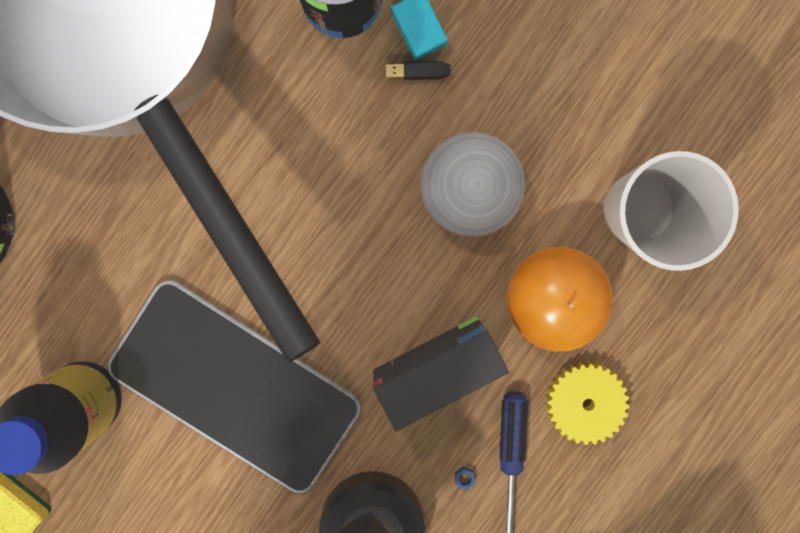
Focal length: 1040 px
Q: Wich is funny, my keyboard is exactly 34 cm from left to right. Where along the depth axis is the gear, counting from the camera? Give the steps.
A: Physical size ≈ 5.2 cm
Endpoints: (558, 428), (616, 377)
Size in the image = sqrt((616 - 558)^2 + (428 - 377)^2) = 77 px
Distance from the camera = focal length * physical size / size in the image = 1040 * 5.2 / 77 = 70.2 cm
